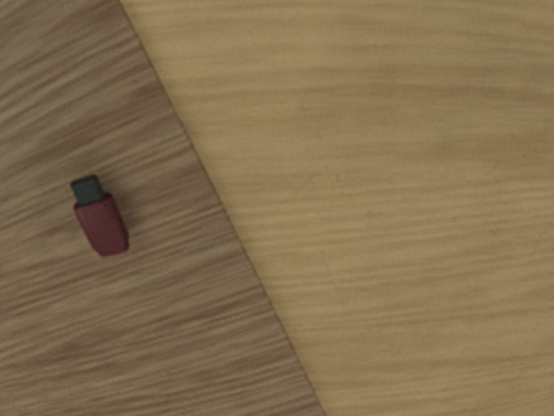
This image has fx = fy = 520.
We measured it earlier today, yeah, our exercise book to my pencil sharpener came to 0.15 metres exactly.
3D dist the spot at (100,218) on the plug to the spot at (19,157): 0.044 metres
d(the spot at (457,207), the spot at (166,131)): 0.137 metres
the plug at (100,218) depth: 0.205 metres
